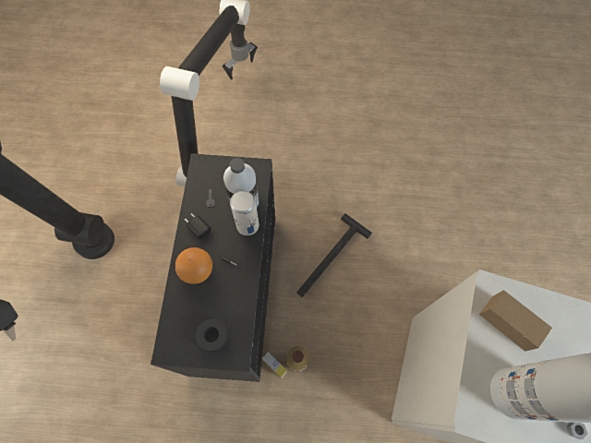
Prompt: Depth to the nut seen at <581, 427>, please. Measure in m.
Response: 0.761 meters.

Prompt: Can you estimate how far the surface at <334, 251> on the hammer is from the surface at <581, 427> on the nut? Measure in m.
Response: 0.779 meters.

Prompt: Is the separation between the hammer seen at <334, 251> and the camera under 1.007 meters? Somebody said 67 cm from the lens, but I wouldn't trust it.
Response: Nope.

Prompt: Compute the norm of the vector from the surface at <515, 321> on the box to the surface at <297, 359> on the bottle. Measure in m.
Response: 0.566 meters.

